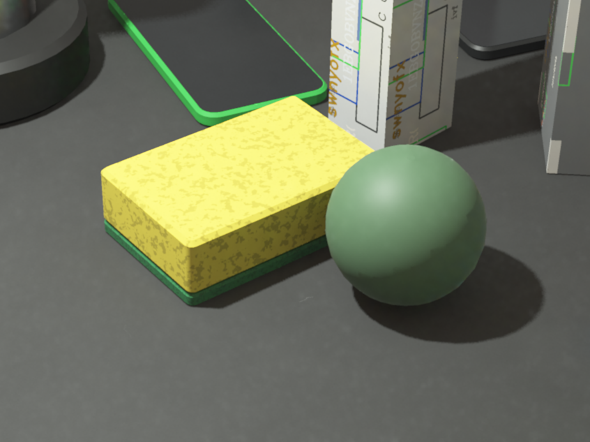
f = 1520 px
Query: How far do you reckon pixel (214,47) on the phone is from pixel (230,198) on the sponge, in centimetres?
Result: Approximately 17.7 cm
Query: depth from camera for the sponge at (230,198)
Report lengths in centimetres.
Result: Approximately 64.6 cm
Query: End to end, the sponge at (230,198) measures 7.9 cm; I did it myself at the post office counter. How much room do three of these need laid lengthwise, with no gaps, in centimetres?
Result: 23.7 cm
